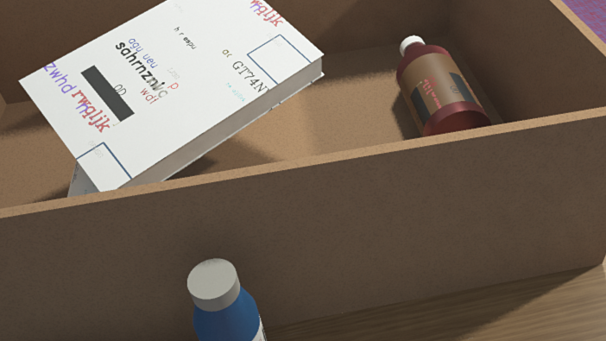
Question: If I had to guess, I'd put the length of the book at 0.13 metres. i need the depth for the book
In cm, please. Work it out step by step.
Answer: Real span ≈ 23.3 cm
Edge pixels: (67, 146), (273, 10)
Span in the image = √((273 − 67)² + (146 − 10)²) = 247 px
Focal length ≈ 570 px
Depth = focal length × real span / span in the image = 570 × 23.3 / 247 = 53.8 cm
